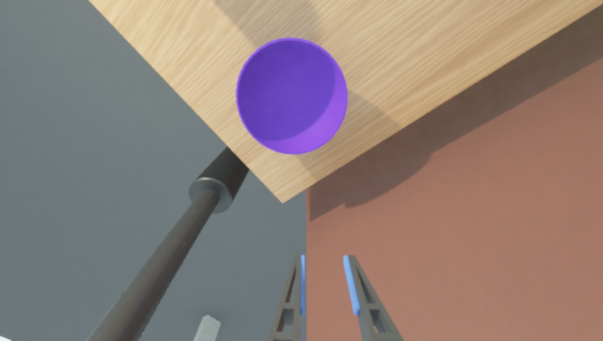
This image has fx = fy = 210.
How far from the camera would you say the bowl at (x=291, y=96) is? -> About 358 millimetres
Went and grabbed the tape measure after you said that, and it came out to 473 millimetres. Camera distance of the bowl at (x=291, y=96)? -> 473 millimetres
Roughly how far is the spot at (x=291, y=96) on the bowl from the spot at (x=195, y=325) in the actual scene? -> About 3493 millimetres
